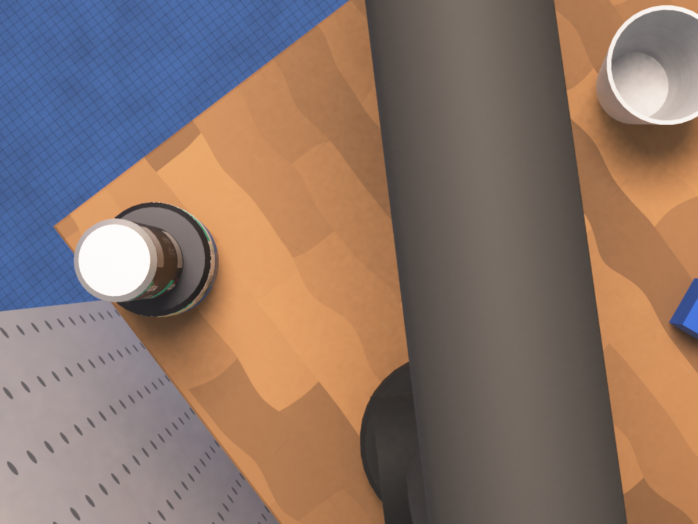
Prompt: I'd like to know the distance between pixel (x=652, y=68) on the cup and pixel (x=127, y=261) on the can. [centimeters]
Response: about 45.6 cm

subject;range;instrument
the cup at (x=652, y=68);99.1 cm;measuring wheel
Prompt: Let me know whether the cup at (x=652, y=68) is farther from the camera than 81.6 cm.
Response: yes

